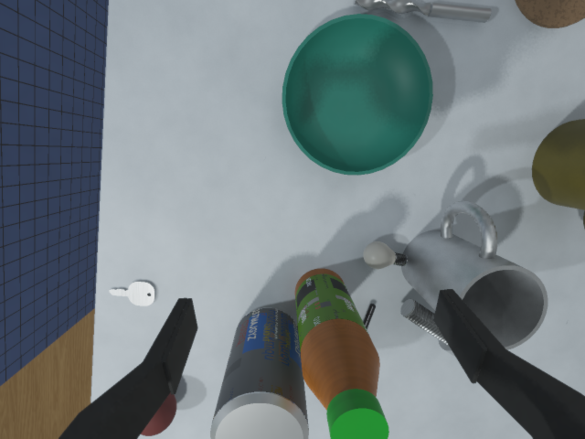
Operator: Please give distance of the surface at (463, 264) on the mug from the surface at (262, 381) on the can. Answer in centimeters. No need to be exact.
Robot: 17
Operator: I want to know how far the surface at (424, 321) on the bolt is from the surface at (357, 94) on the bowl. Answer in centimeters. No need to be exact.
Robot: 22
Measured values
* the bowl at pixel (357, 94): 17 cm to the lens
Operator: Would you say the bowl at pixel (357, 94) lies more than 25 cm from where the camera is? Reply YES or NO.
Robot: NO
